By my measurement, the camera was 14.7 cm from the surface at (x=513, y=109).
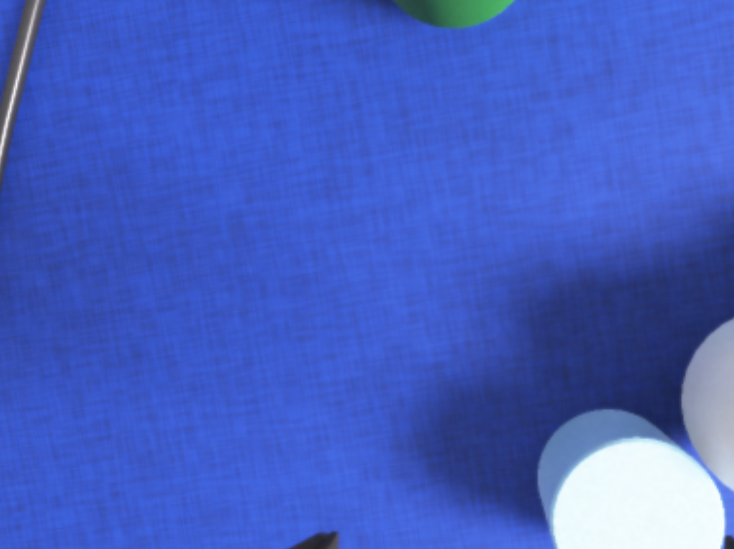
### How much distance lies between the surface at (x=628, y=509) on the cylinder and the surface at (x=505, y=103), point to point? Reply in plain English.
Taking depth into account, the surface at (x=628, y=509) on the cylinder and the surface at (x=505, y=103) are 11 cm apart.

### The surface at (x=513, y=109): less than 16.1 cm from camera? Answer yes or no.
yes

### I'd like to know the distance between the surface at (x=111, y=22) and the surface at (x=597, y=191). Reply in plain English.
A straight line from the surface at (x=111, y=22) to the surface at (x=597, y=191) would be 14.9 cm long.

